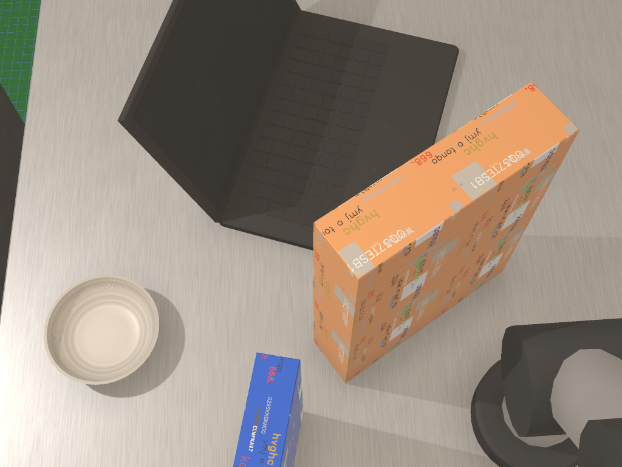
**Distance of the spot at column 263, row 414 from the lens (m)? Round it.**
0.64 metres.

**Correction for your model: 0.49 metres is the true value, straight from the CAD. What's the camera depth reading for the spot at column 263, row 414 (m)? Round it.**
0.49 metres.

